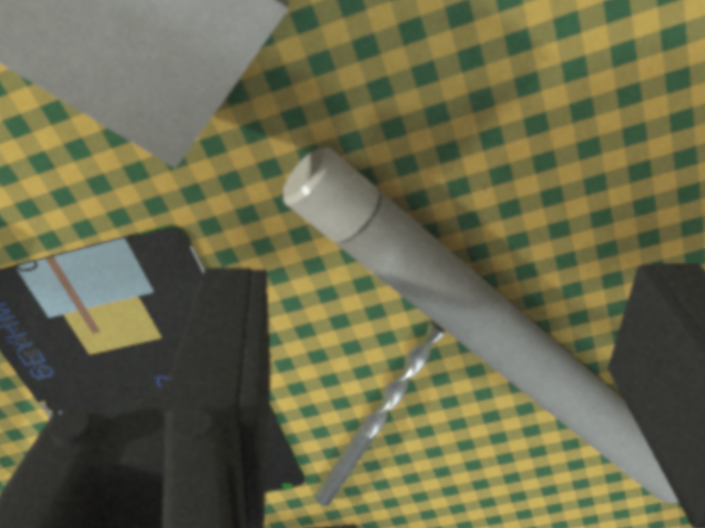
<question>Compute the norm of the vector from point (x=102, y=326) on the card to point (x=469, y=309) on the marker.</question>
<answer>Roughly 0.08 m.</answer>
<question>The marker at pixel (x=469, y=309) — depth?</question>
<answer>Roughly 0.138 m from the viewpoint.</answer>
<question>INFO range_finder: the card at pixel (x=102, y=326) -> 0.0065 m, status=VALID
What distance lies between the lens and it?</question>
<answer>0.0065 m can't be right. It looks like about 0.153 m.</answer>
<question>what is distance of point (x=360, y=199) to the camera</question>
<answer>It's 0.124 m away.</answer>
